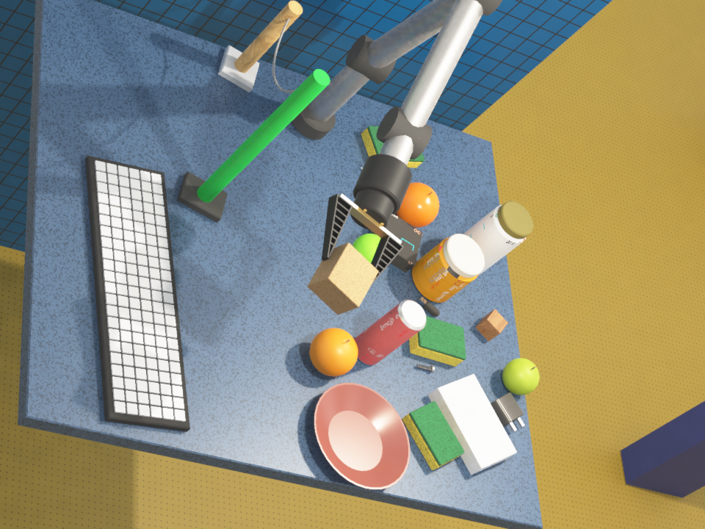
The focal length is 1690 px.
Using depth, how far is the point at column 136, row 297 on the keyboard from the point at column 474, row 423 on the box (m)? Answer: I get 0.61 meters.
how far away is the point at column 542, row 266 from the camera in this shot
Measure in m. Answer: 4.43 meters or so.
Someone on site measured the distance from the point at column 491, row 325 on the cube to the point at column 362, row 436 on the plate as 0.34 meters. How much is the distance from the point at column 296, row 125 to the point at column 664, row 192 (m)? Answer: 2.13 meters
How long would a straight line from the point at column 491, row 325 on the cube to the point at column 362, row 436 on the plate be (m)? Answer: According to the information above, 0.34 meters.
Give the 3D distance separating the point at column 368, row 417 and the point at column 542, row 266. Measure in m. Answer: It comes to 1.75 meters.
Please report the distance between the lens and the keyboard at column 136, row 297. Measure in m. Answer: The depth is 2.28 meters.
